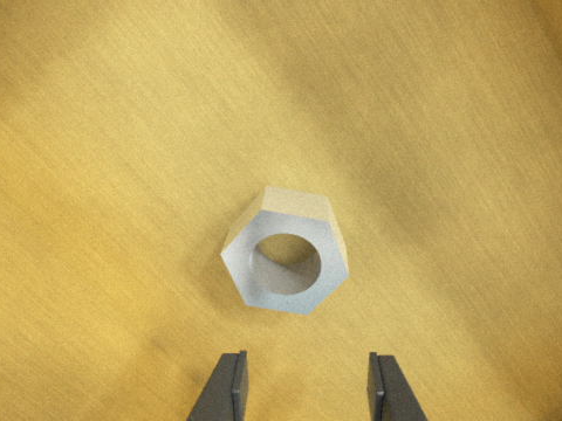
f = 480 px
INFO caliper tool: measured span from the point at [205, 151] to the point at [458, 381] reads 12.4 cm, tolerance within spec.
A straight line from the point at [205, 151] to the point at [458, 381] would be 12.4 cm long.
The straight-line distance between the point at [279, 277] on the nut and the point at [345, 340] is 4 cm.
